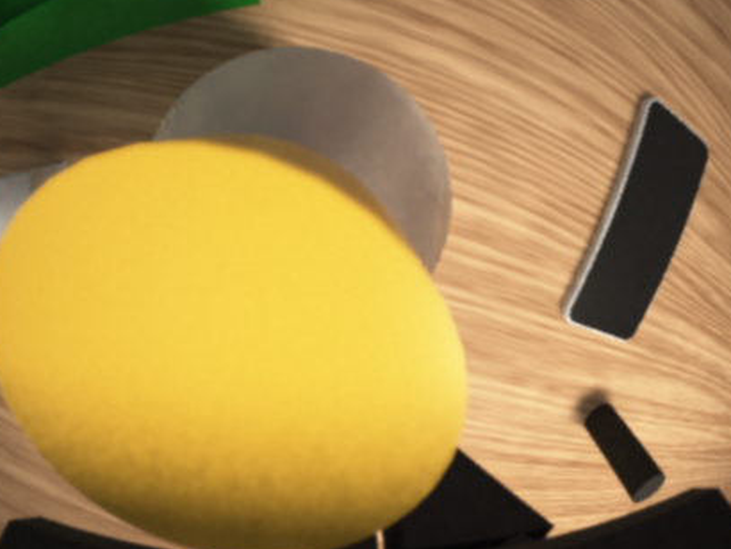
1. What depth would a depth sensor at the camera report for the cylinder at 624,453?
~22.6 cm
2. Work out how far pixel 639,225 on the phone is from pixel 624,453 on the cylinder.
~16.2 cm
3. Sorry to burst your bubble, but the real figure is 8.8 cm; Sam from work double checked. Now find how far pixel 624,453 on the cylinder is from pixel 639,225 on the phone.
8.8 cm
